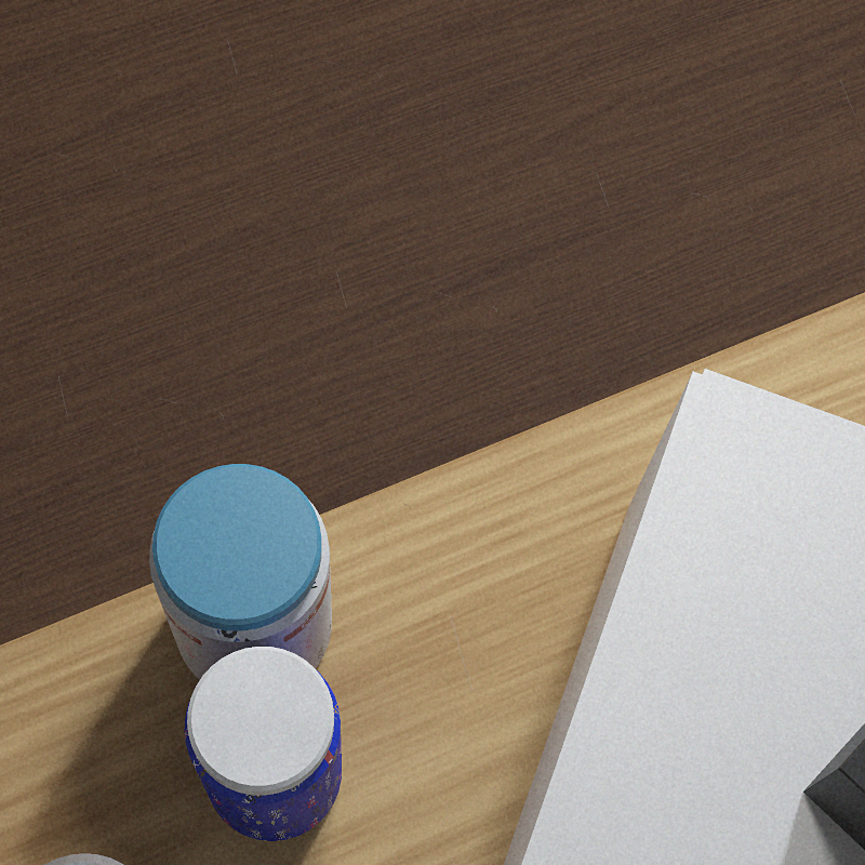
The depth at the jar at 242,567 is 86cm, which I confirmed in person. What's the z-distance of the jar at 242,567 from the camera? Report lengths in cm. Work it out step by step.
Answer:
Depth ≈ 86.0 cm, as given
There's nothing to calculate: the depth is 86.0 cm.
